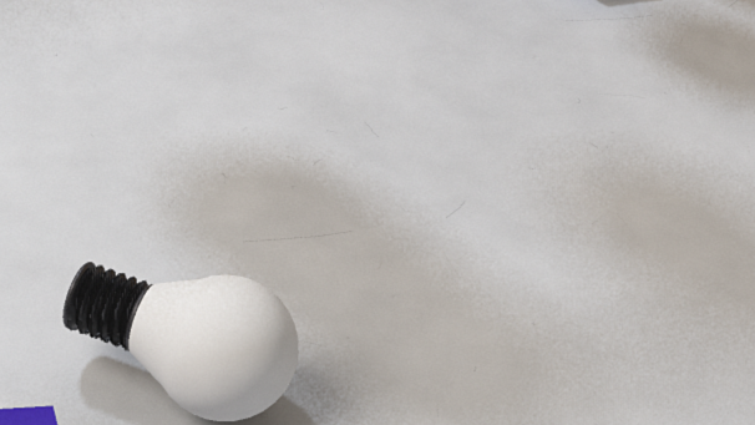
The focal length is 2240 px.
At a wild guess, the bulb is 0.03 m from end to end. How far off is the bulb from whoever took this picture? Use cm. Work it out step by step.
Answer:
True size ≈ 7.5 cm
Edges: (87, 335), (297, 355)
Apparent size = √((297 − 87)² + (355 − 335)²) = 211 px
Depth = focal length × true size / apparent size = 2240 × 7.5 / 211 = 79.6 cm
